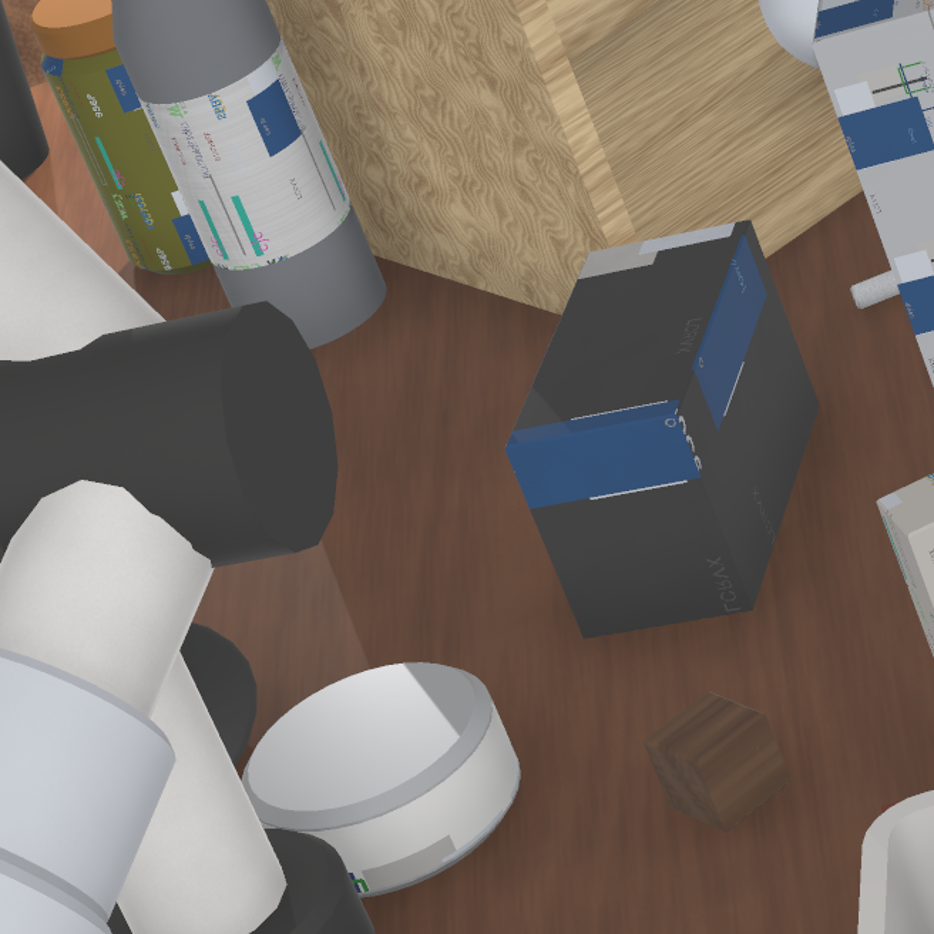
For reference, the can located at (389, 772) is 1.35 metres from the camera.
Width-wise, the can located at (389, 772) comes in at 0.08 metres.
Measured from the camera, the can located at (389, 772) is 1.35 metres away.
